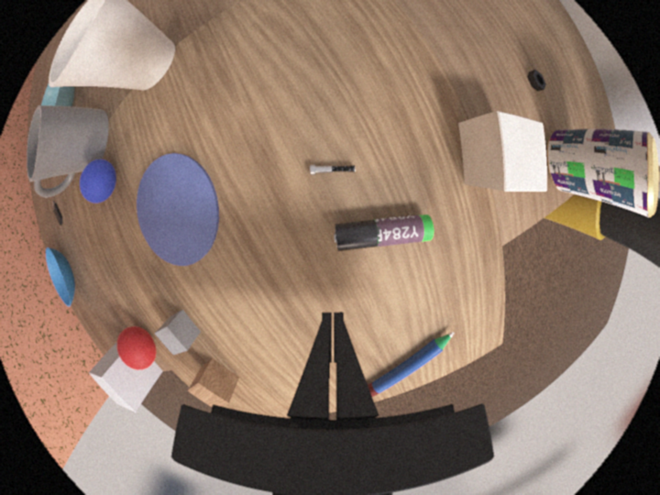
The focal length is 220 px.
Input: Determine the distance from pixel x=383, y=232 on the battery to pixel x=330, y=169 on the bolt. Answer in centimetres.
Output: 5.2 cm
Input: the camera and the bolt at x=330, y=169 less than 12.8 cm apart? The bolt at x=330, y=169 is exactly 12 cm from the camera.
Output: yep
